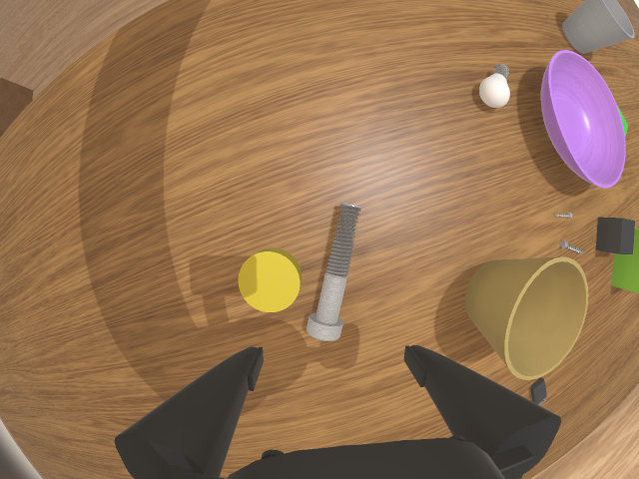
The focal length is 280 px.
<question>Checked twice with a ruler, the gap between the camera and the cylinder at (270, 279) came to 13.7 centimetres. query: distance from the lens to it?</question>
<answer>13.7 centimetres</answer>
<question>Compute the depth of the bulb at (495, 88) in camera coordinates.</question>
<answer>about 12.6 centimetres</answer>
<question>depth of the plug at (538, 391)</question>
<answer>about 15.8 centimetres</answer>
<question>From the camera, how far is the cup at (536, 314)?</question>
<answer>about 13.3 centimetres</answer>
